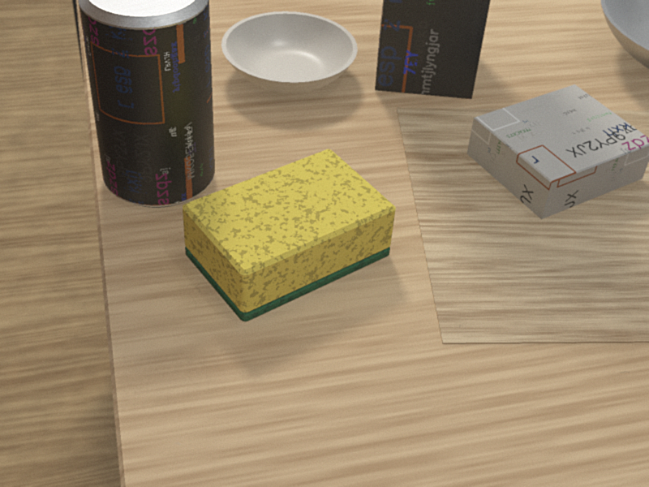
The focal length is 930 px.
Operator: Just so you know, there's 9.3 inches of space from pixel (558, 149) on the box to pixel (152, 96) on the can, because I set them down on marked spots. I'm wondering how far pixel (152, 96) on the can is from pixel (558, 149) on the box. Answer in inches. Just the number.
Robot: 9.3
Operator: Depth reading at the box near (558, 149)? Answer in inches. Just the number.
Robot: 21.4
